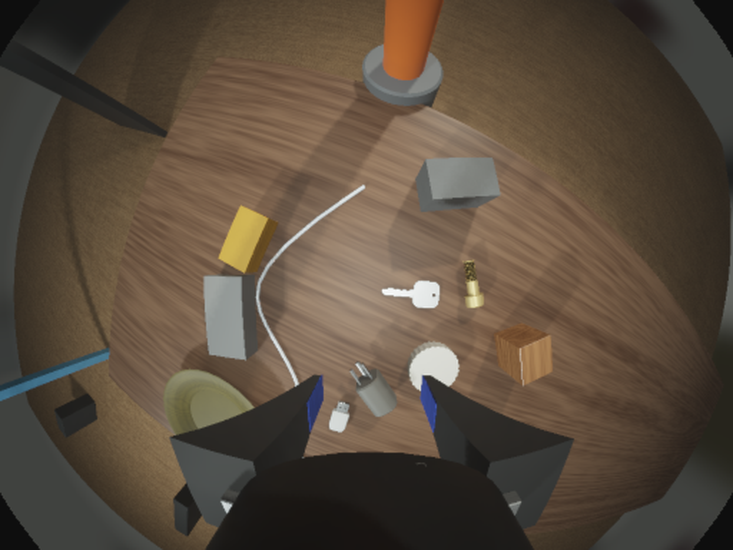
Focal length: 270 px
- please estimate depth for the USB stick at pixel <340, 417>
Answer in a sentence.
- The distance from the camera to the USB stick at pixel <340, 417> is 25.5 centimeters.
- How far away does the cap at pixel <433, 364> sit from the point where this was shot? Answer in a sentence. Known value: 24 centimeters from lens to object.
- The camera depth at the cap at pixel <433, 364> is 24 centimeters.
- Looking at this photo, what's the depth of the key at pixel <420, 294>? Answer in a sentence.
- The camera is separated from the key at pixel <420, 294> by 25.1 centimeters.
